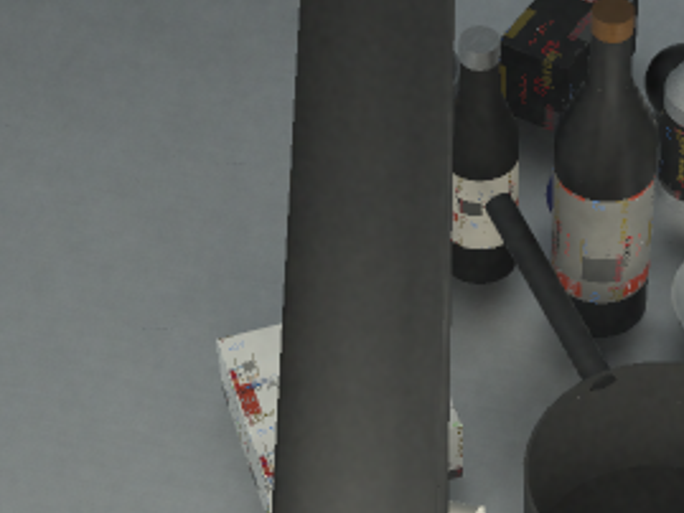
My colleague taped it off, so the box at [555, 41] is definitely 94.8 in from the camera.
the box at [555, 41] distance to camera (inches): 94.8
